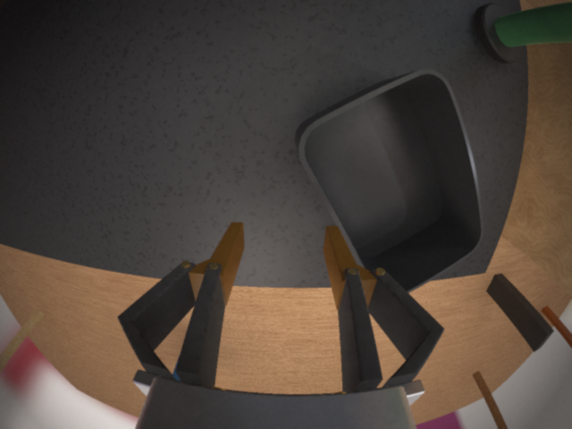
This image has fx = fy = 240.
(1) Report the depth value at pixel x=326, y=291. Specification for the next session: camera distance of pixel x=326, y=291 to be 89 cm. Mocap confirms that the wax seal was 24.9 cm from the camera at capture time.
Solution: 112.7 cm
